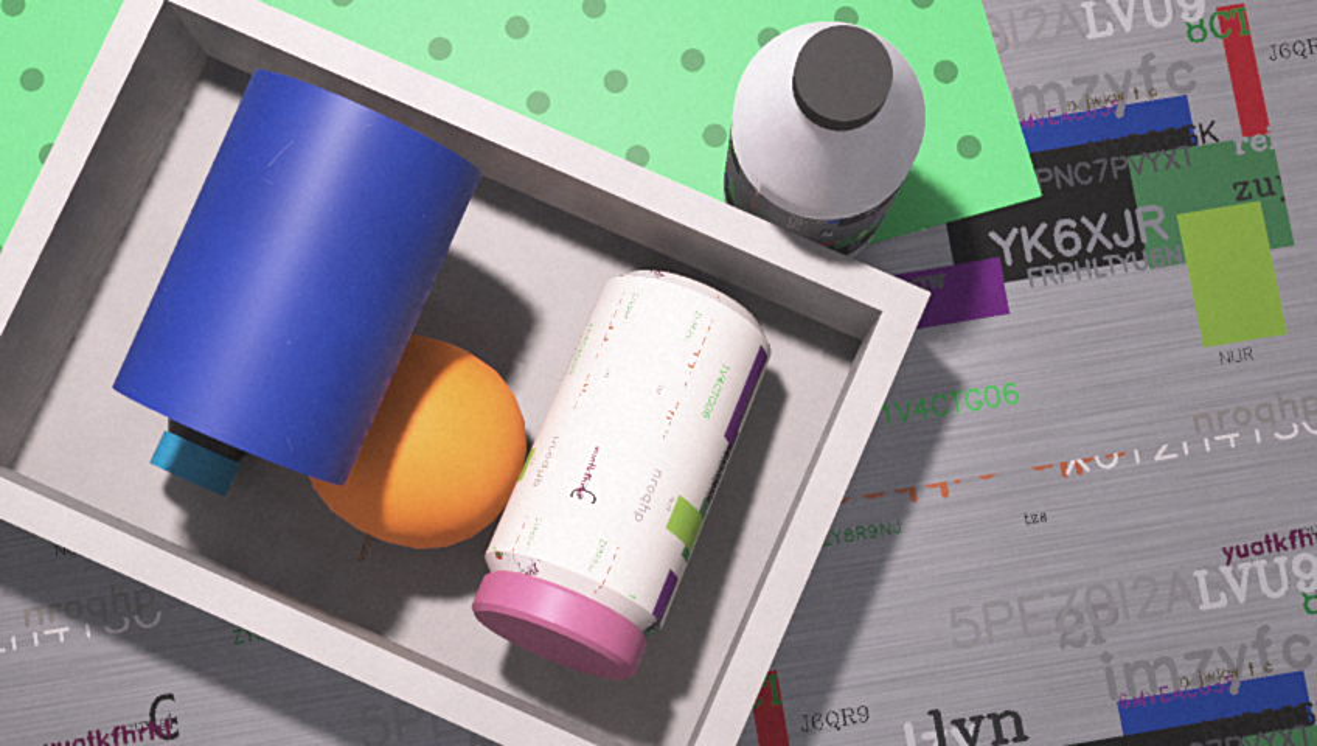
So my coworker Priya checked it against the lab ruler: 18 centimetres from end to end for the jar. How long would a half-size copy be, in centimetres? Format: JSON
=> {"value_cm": 9}
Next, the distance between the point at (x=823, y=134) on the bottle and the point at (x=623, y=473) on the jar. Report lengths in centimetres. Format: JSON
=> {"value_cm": 17.2}
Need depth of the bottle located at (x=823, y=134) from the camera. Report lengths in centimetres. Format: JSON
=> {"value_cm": 81.9}
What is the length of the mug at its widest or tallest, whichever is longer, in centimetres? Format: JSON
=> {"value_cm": 14}
